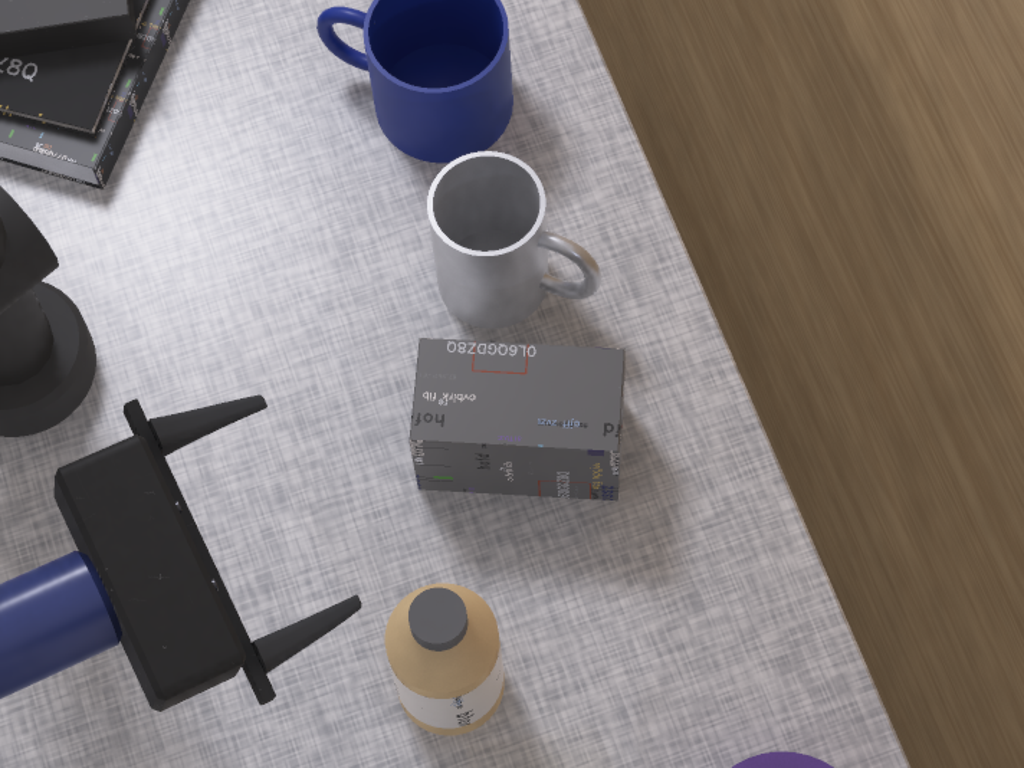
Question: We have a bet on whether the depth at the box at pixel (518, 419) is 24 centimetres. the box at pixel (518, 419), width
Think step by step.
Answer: Depth ~ 132.1 cm
Opposite edges: (412, 413), (621, 424)
Apparent size = sqrt((621 - 412)**2 + (424 - 413)**2) = 209 px
Focal length ~ 2410 px
Physical size = depth * apparent size / focal length = 132.1 * 209 / 2410 = 11.5 cm
